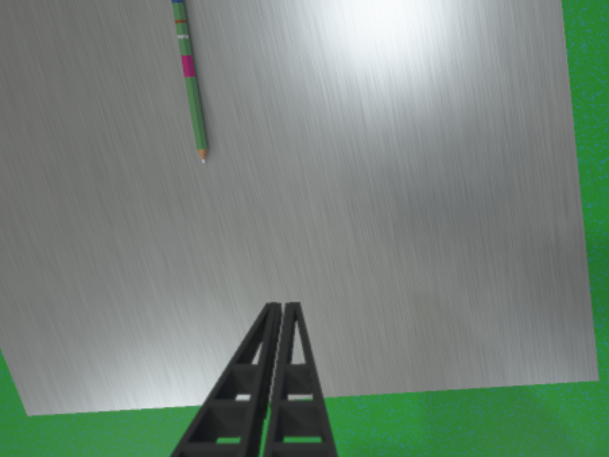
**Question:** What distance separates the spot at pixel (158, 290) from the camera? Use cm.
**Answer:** 35.6 cm.

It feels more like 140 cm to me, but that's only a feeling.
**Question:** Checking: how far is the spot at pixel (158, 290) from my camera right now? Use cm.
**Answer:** 35.6 cm.

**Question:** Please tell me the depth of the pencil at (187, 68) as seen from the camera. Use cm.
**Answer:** 29.7 cm.

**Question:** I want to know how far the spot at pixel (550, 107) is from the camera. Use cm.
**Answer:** 25 cm.

